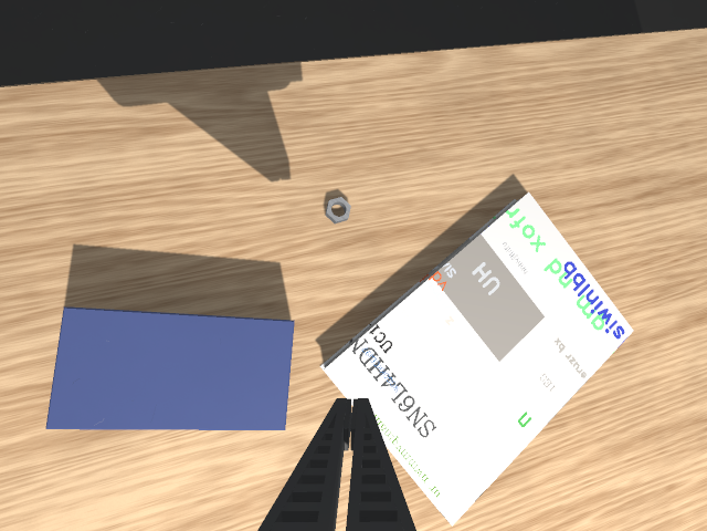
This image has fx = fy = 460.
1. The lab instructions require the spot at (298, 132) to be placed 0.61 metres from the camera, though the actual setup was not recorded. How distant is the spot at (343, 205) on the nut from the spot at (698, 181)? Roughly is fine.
~0.33 metres
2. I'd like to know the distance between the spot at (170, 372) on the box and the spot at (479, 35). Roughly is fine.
~1.2 metres
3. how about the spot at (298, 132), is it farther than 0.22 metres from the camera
yes
